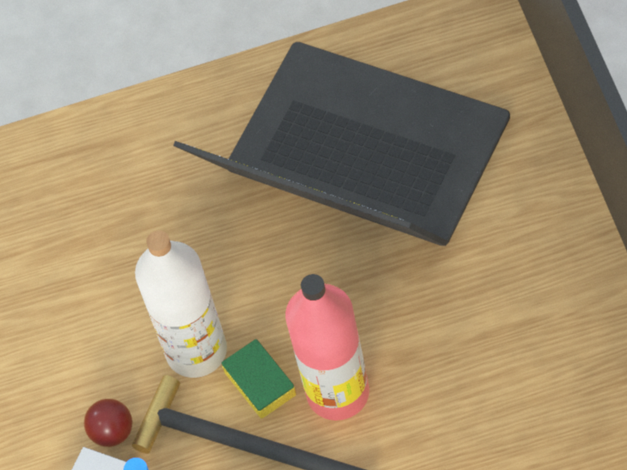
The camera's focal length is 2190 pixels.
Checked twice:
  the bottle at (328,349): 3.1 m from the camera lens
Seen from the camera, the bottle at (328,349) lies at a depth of 3.1 m.
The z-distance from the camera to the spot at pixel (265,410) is 3.3 m.
